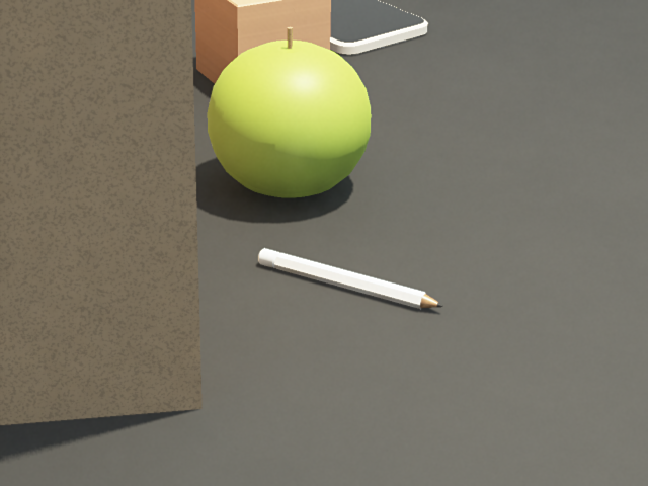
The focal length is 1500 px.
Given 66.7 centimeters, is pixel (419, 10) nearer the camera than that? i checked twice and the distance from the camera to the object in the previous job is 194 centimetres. No
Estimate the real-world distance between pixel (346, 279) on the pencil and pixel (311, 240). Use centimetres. 4.9 centimeters
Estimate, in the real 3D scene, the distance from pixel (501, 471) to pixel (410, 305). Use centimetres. 11.9 centimeters
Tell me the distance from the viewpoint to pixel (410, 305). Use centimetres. 64.6 centimeters
